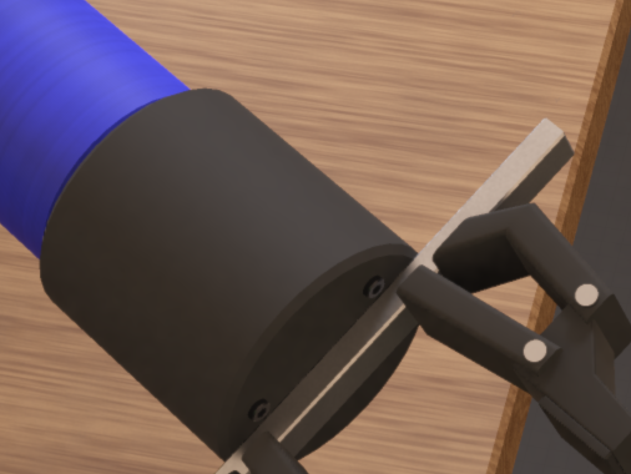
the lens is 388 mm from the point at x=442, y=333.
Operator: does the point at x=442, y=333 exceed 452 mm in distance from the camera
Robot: no
